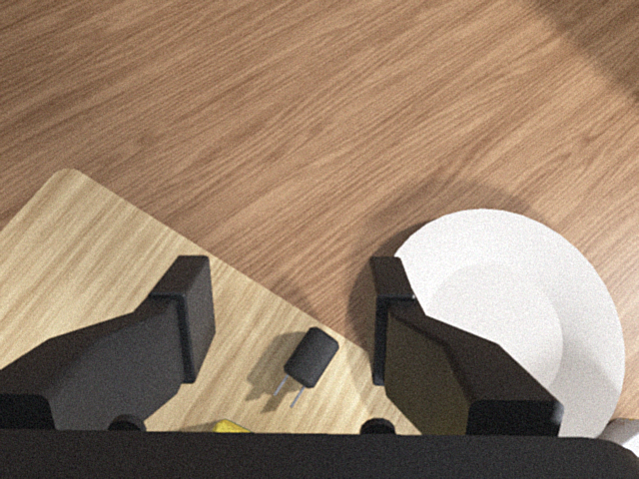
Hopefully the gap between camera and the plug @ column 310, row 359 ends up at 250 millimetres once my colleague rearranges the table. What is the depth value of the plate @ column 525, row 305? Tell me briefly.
Depth: 337 millimetres.
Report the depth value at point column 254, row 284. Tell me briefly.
323 millimetres from the camera.
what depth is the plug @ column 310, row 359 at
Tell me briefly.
The plug @ column 310, row 359 sits about 291 millimetres away.
